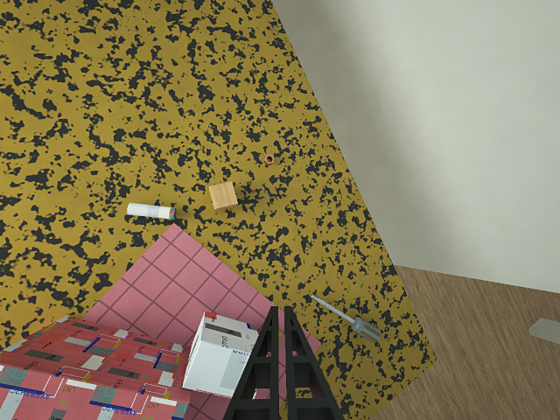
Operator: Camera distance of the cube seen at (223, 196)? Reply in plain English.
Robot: 28.3 cm or so.
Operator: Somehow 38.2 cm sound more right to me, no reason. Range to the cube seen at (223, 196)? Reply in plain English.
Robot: The cube seen at (223, 196) sits about 28.3 cm away.
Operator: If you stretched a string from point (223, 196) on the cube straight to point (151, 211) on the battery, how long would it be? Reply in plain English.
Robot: About 8.4 cm, straight-line.
